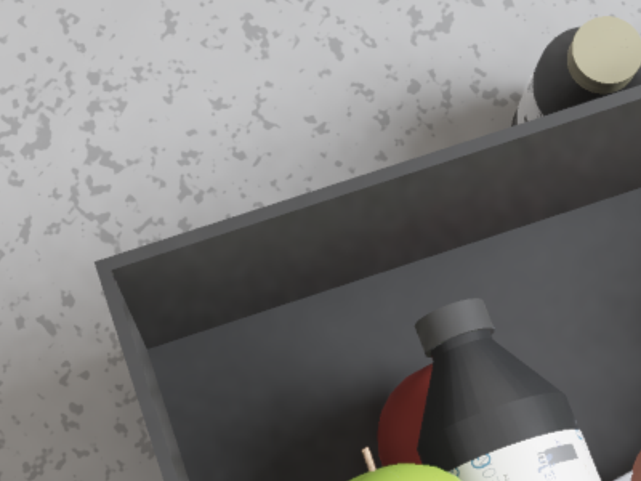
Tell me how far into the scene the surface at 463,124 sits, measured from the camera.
78.2 cm.

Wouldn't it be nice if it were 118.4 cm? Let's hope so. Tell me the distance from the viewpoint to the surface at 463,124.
78.2 cm.

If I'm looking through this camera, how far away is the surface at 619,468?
73.8 cm.

